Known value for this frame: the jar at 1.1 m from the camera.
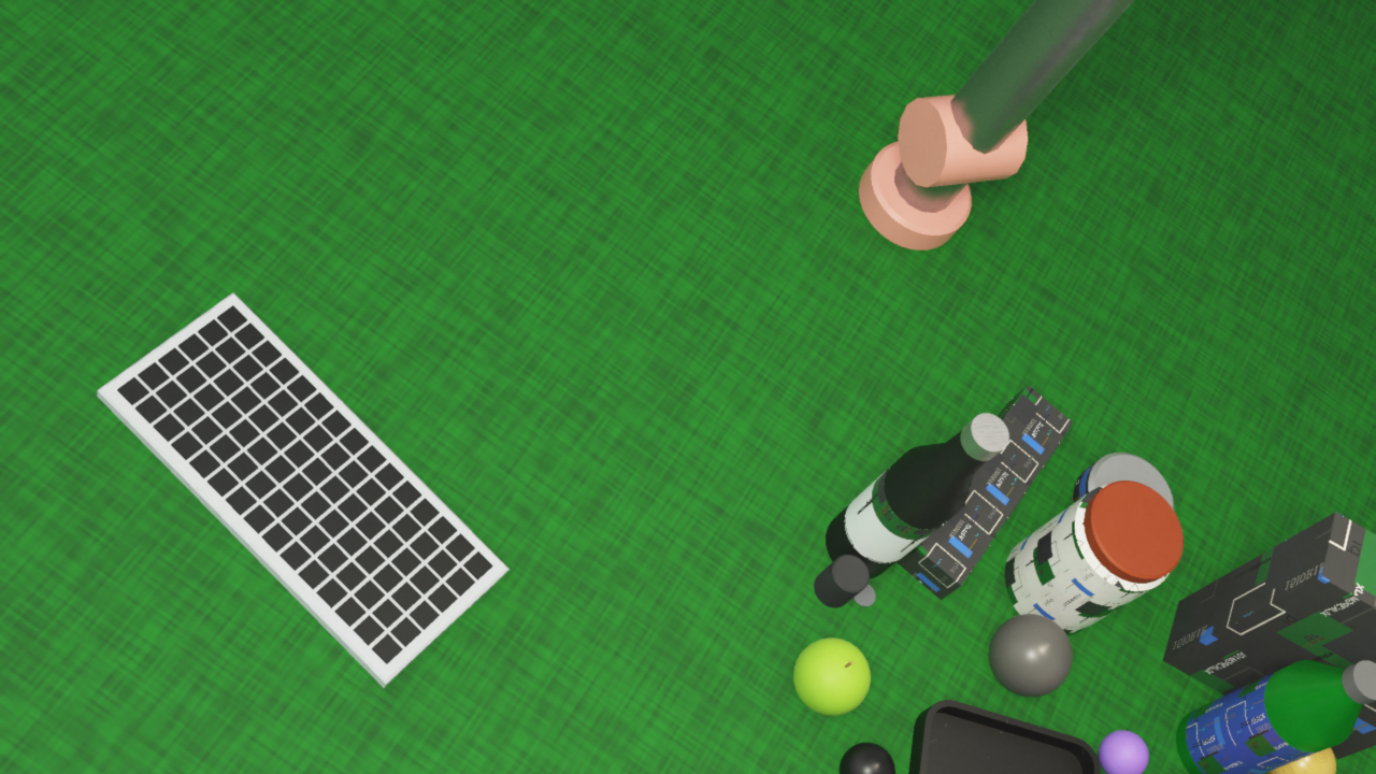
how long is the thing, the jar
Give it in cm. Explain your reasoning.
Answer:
Distance from the camera ≈ 110.0 cm (from the question)
Endpoints: (1013, 604), (1172, 509)
Size in the image = √((1172 − 1013)² + (604 − 509)²) = 185 px
Focal length ≈ 1730 px
Actual size = distance from the camera × size in the image ÷ focal length = 110.0 × 185 ÷ 1730 = 11.8 cm
